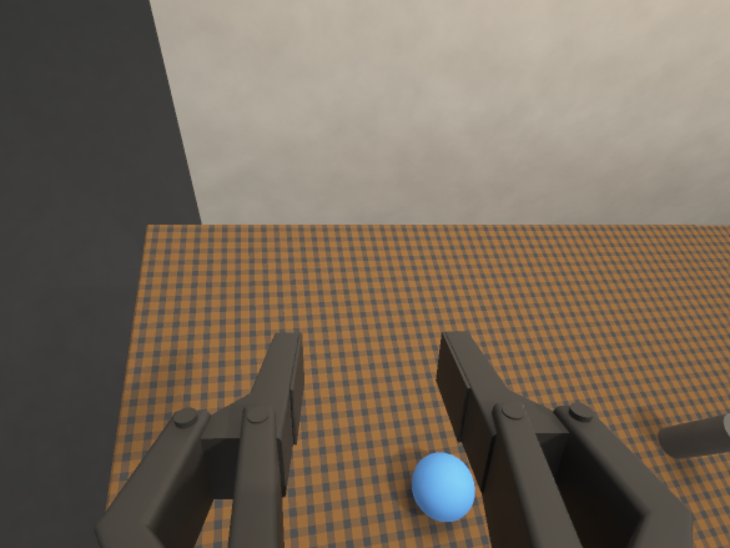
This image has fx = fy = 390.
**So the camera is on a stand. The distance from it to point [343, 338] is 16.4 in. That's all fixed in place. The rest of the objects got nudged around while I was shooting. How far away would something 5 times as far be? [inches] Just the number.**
82

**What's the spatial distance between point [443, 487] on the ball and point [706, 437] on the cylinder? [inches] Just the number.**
10.9

